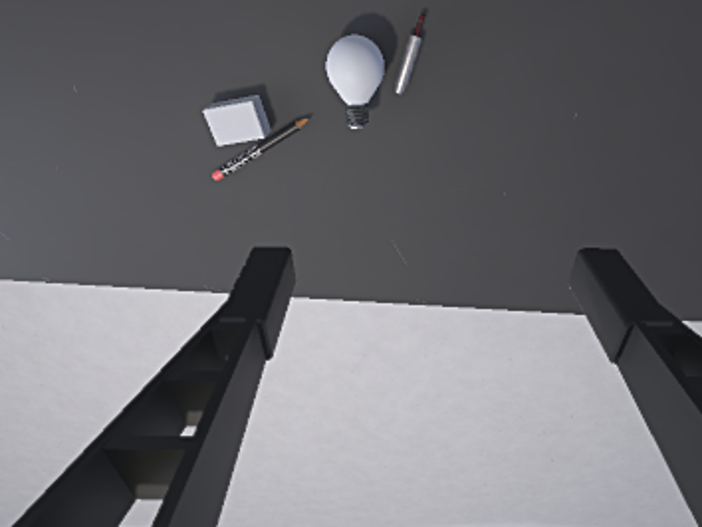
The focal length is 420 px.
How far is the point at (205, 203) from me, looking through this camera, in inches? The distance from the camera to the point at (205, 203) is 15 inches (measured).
15 inches
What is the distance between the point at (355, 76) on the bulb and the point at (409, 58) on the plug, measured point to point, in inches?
around 2 inches
